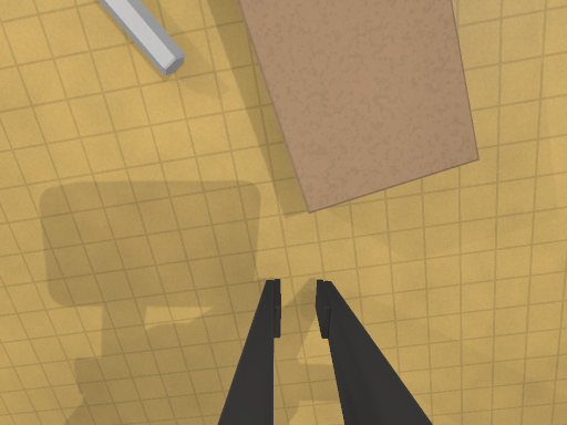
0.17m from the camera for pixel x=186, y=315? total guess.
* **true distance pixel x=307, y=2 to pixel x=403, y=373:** 0.144m
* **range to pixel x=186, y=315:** 0.136m
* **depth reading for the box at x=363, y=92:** 0.088m
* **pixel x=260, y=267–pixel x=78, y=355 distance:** 0.094m
